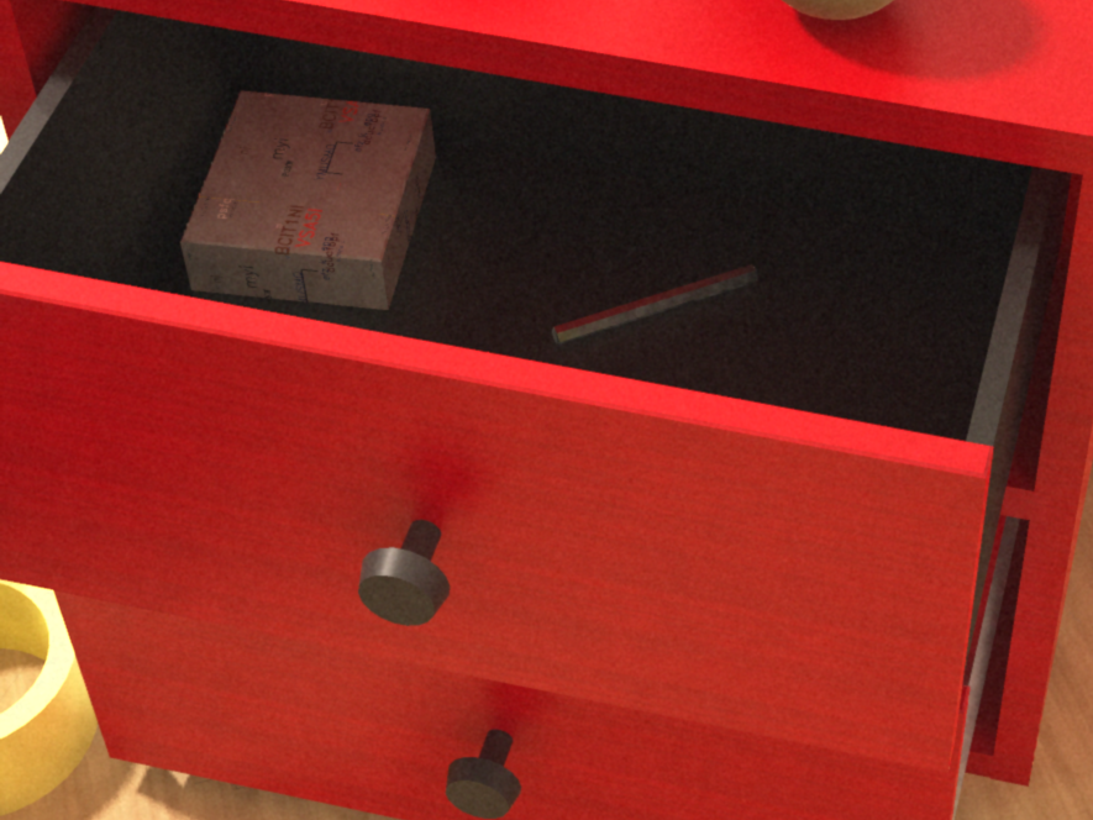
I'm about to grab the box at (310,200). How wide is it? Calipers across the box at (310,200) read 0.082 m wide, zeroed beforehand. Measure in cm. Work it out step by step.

Real span = 8.2 cm (given)
No estimate is needed, so the answer is 8.2 cm.
